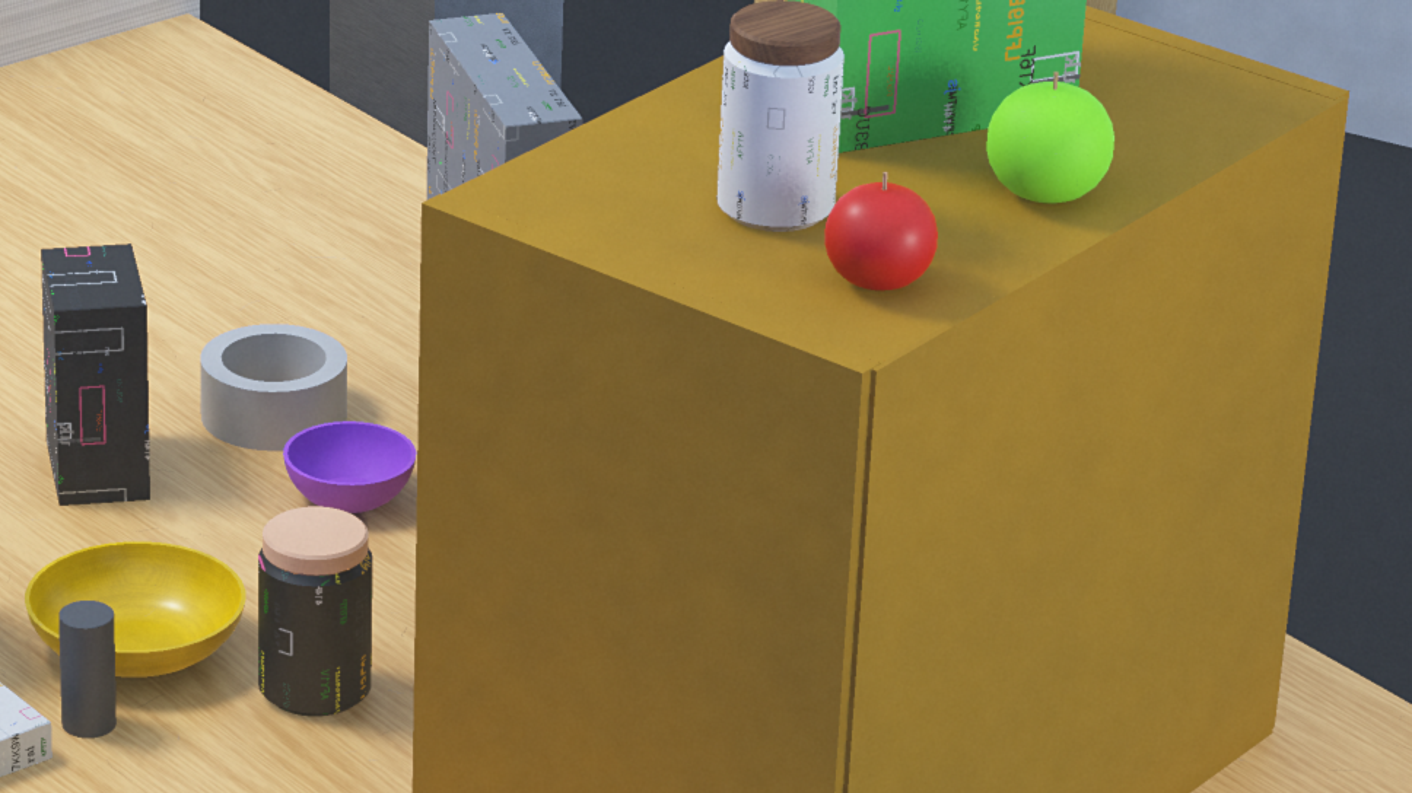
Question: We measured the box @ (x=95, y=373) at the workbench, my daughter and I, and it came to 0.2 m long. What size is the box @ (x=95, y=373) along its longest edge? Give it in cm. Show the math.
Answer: Real size ~ 20.0 cm (from the question)
No estimate is needed, so the answer is 20.0 cm.
